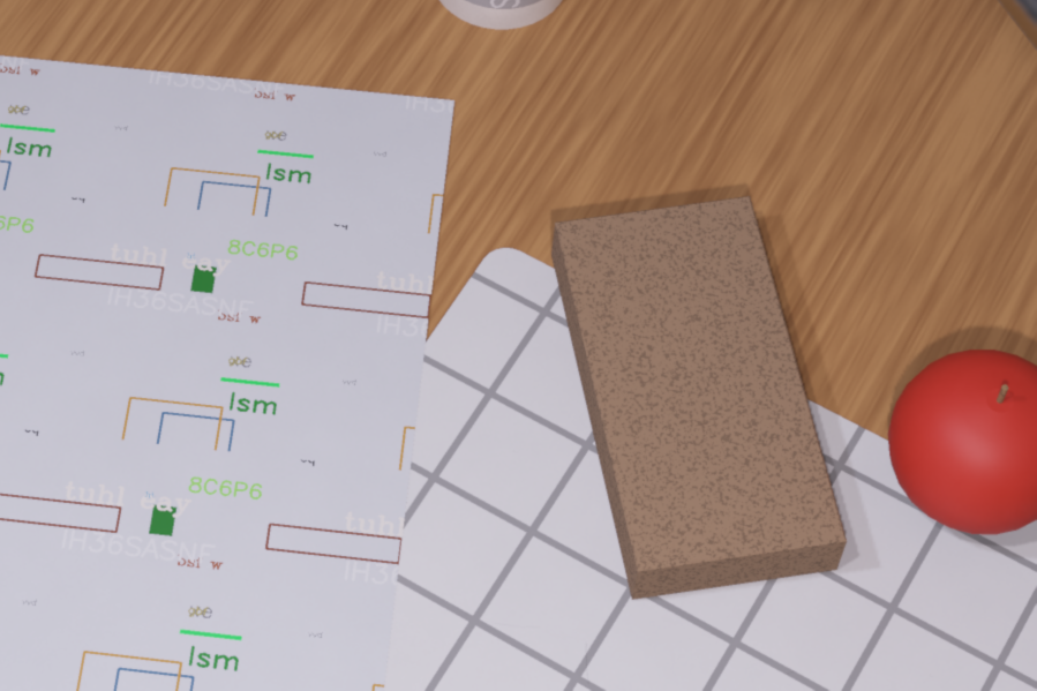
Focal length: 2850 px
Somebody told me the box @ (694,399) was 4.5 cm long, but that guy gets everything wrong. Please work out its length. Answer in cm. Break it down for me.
Depth ≈ 113.5 cm
Endpoints: (654, 209), (742, 583)
Apparent size = √((742 - 654)² + (583 - 209)²) = 384 px
Physical size = depth × apparent size / focal length = 113.5 × 384 / 2850 = 15.3 cm
